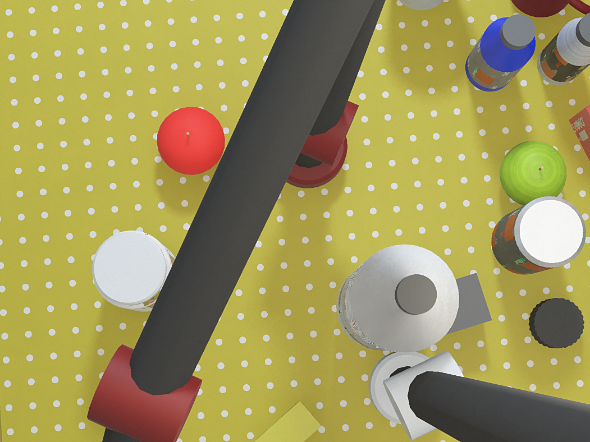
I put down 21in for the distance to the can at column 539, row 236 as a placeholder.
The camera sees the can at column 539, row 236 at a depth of 41.4in.
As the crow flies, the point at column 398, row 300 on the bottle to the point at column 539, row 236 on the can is 9.8in.
